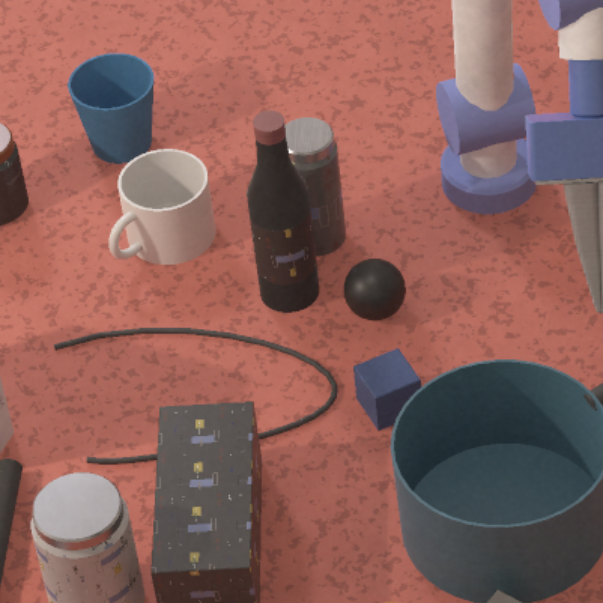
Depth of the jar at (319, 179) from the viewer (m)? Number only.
2.71

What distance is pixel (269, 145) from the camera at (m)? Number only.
2.6

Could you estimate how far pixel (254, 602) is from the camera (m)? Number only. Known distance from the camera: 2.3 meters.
2.3

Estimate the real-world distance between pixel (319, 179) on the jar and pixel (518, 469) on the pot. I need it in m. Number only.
0.34

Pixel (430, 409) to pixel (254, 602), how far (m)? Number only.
0.23

